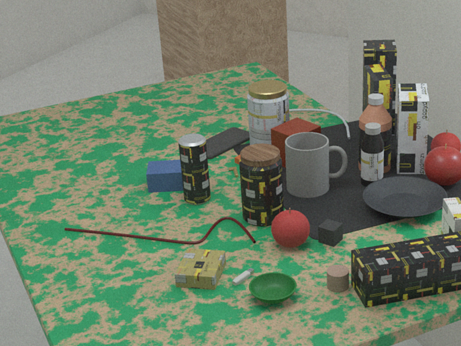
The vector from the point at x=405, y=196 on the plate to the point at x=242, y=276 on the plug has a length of 40 cm.
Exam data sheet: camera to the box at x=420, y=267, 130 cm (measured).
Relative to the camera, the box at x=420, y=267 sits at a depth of 130 cm.
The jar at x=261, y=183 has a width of 8 cm.
